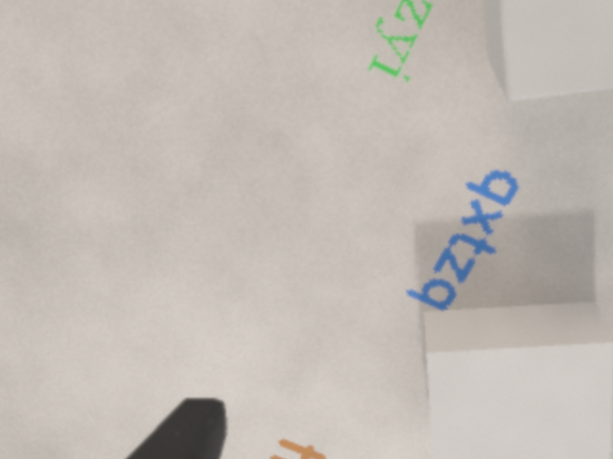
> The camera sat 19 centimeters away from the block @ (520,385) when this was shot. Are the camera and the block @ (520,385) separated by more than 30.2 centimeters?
no
